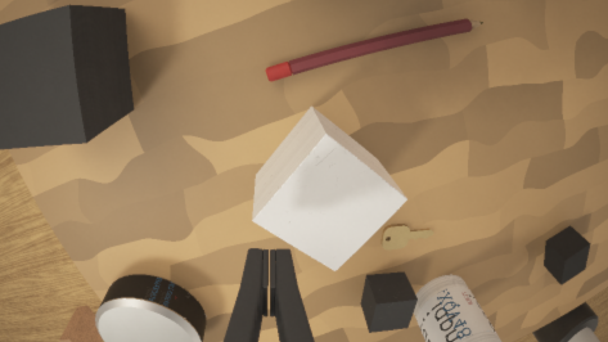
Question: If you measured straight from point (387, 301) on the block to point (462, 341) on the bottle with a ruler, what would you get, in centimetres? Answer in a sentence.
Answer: My estimate is 6.2 cm.

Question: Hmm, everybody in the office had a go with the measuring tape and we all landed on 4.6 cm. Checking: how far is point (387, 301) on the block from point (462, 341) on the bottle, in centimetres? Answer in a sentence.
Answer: It comes to 4.6 cm.

